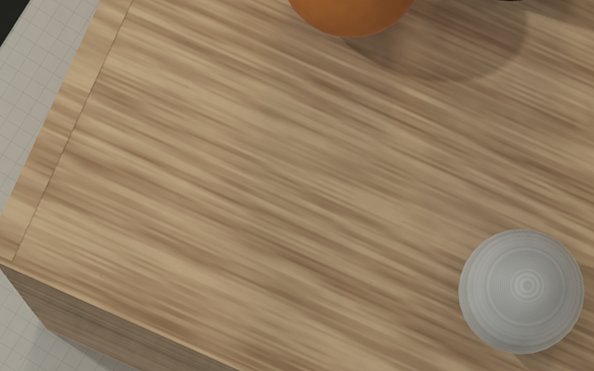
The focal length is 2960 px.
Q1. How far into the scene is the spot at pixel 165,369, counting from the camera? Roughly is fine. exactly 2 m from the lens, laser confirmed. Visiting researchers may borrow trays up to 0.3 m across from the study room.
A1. 2 m.

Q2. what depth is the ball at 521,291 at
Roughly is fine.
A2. About 1.6 m.

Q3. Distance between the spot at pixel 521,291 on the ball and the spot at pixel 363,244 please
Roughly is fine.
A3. About 0.1 m.

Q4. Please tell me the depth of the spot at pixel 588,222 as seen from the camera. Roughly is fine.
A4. About 1.7 m.

